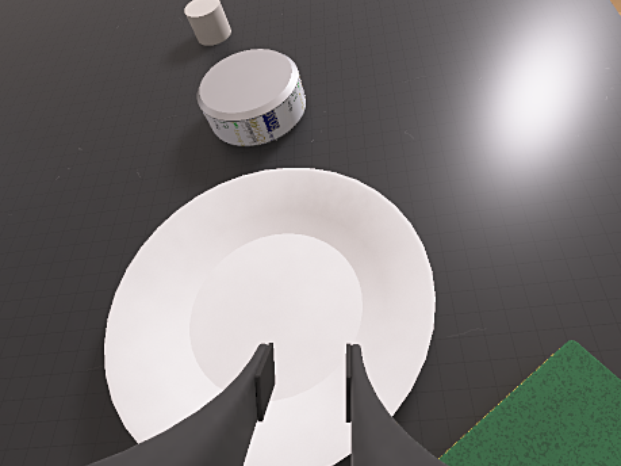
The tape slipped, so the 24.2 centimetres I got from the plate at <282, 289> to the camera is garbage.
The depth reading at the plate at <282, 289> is 25.7 centimetres.
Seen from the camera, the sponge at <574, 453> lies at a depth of 15.3 centimetres.
